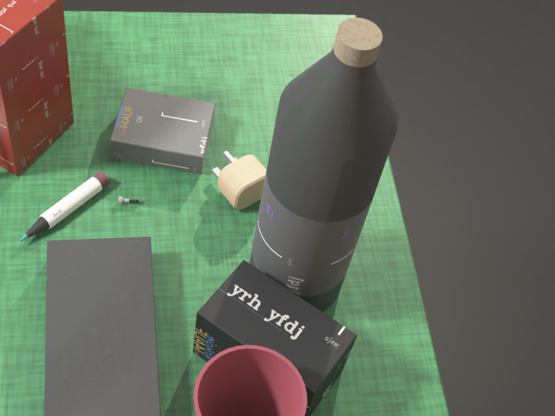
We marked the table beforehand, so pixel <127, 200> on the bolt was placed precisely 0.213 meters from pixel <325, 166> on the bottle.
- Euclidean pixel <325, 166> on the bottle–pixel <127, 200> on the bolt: 0.213 meters
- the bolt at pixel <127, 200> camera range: 0.644 meters
